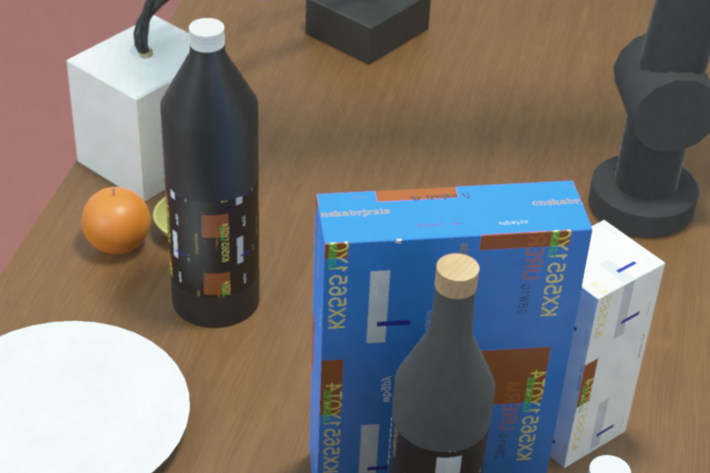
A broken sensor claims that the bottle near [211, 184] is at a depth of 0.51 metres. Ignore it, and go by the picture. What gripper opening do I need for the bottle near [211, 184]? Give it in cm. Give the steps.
Depth ≈ 132.2 cm
Opposite edges: (164, 173), (257, 172)
Apparent size = √((257 − 164)² + (173 − 172)²) = 93 px
Focal length ≈ 1450 px
Actual size = depth × apparent size ÷ focal length = 132.2 × 93 ÷ 1450 = 8.5 cm
